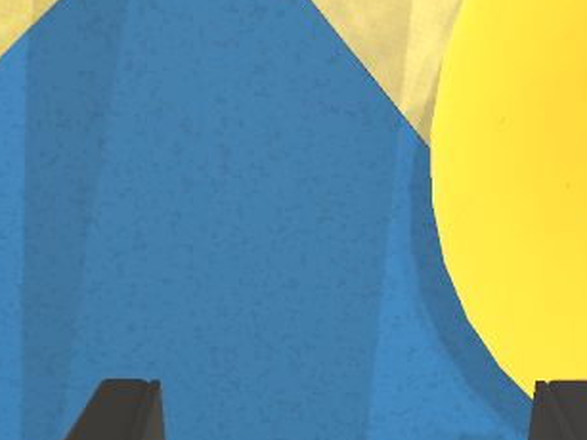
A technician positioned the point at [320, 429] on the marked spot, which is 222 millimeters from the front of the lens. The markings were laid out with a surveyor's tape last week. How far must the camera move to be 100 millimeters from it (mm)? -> 122
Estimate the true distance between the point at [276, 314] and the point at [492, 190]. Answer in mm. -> 68
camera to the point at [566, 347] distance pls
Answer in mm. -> 189
